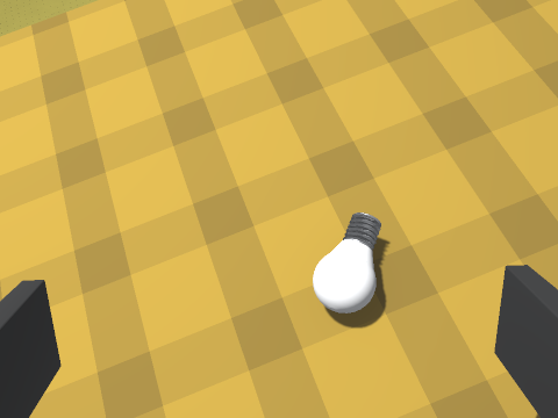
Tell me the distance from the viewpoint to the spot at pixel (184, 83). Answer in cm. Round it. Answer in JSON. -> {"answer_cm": 25}
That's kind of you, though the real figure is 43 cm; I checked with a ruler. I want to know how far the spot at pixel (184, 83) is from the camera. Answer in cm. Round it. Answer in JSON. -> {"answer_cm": 43}
